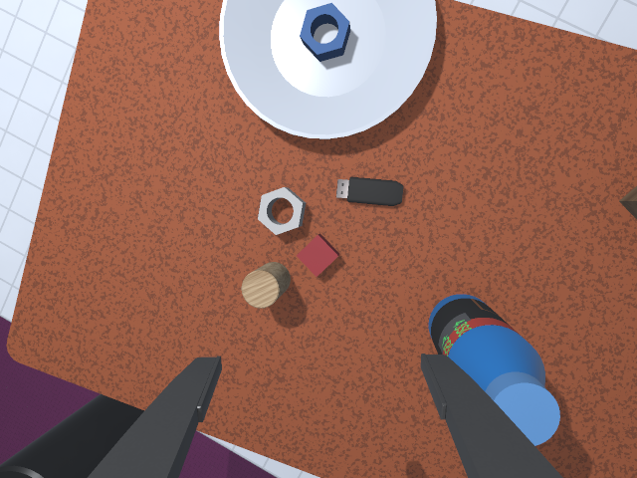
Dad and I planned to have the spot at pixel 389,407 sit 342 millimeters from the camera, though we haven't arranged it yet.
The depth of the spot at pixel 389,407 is 355 millimeters.
